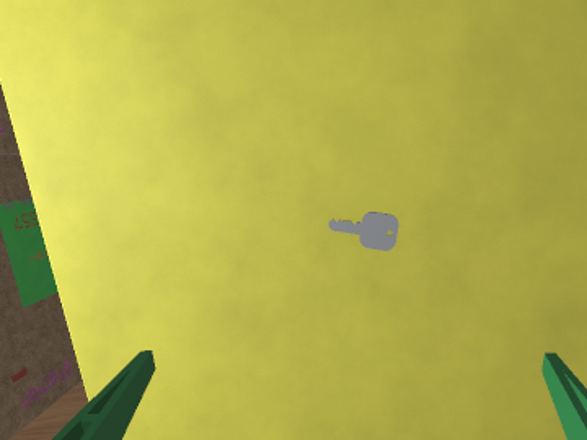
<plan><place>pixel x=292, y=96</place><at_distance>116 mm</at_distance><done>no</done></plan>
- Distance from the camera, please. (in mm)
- approximately 362 mm
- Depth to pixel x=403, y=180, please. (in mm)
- approximately 359 mm
